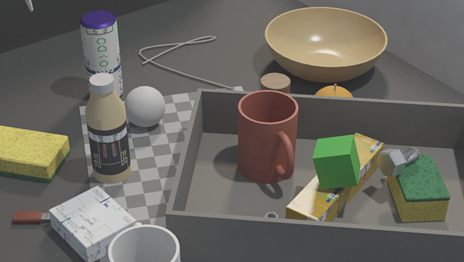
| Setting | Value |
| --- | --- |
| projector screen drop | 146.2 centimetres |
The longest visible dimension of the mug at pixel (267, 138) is 12.4 centimetres.
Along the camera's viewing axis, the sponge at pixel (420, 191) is 93.2 centimetres out.
